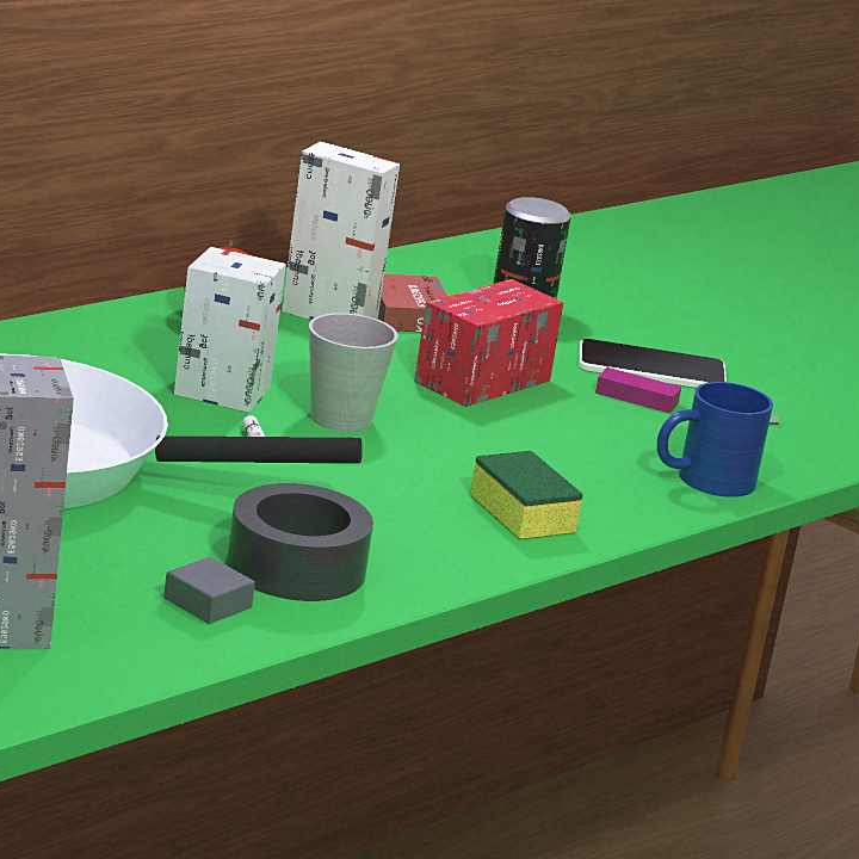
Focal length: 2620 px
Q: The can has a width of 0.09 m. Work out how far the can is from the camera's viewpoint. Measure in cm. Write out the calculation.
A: True size ≈ 9.0 cm (as stated)
Endpoints: (500, 240), (564, 251)
Apparent size = √((564 − 500)² + (251 − 240)²) = 65 px
Distance from the camera = focal length × true size / apparent size = 2620 × 9.0 / 65 = 362.8 cm
